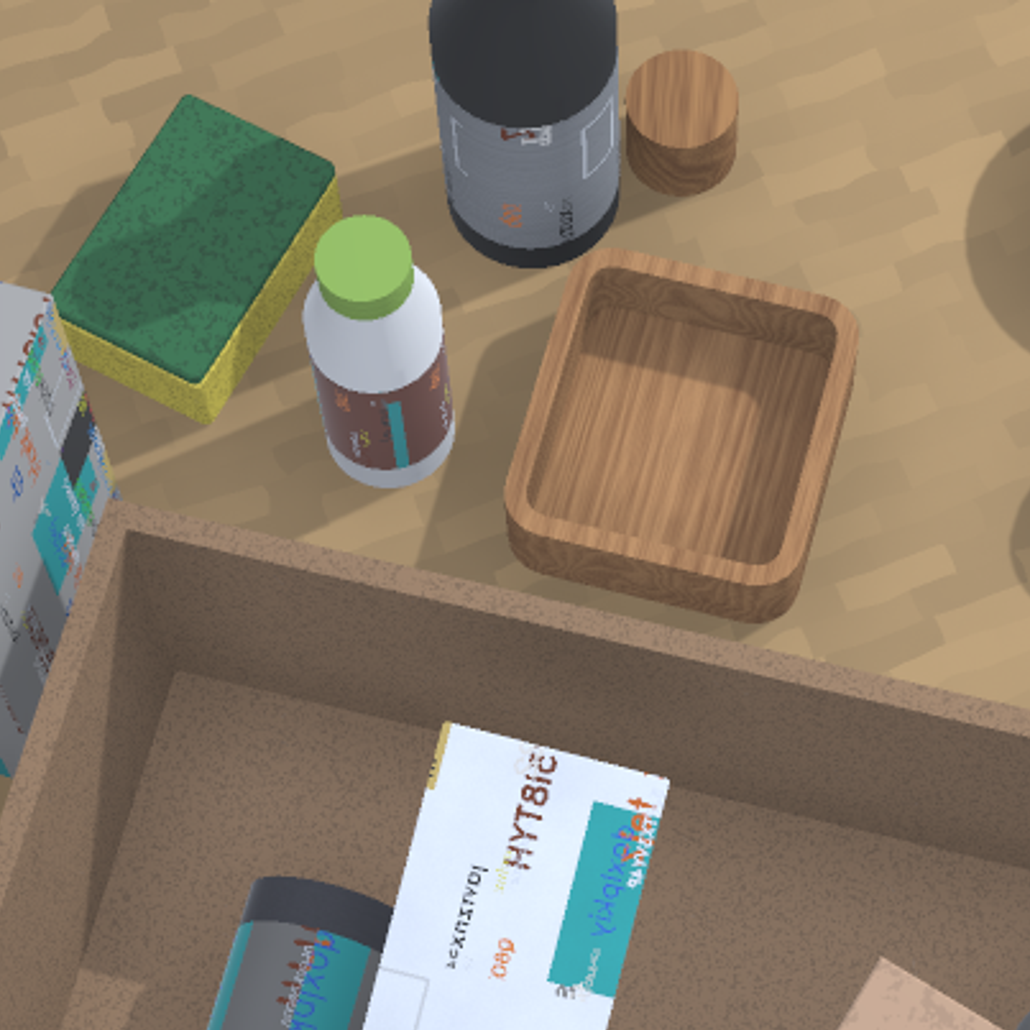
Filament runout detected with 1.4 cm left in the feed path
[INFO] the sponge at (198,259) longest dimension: 9.9 cm
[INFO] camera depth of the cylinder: 119 cm
